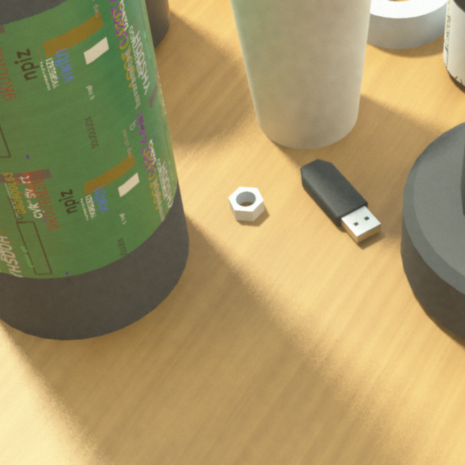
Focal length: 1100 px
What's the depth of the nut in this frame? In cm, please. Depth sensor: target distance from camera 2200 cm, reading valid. Roughly 46.7 cm. The 2200 cm figure must have the wrong number or unit.
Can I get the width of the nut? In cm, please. 1.4 cm
